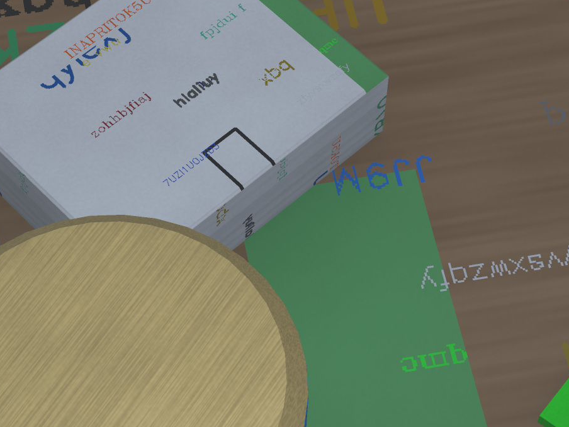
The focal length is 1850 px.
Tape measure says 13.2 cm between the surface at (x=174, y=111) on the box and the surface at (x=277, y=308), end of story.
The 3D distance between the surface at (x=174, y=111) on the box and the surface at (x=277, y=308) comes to 13.2 cm.
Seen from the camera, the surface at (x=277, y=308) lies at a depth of 34.7 cm.
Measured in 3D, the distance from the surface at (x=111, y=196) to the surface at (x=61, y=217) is 1.4 cm.
